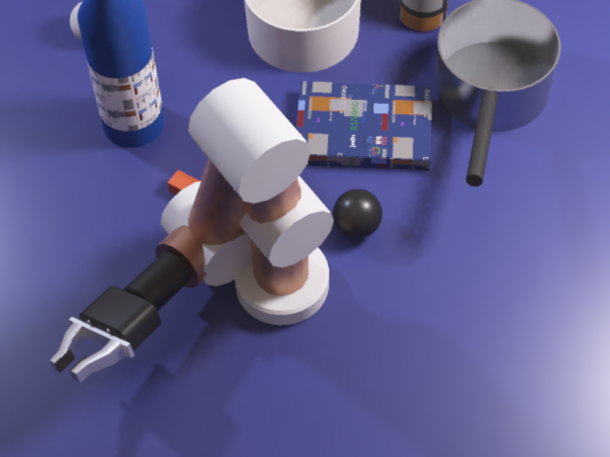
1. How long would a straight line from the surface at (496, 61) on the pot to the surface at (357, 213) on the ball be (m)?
Around 0.37 m, point to point.
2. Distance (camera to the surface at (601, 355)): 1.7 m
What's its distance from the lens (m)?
1.7 m.
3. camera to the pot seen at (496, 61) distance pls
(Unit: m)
It's 1.95 m away.
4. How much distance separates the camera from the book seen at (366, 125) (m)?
The camera is 1.87 m from the book seen at (366, 125).
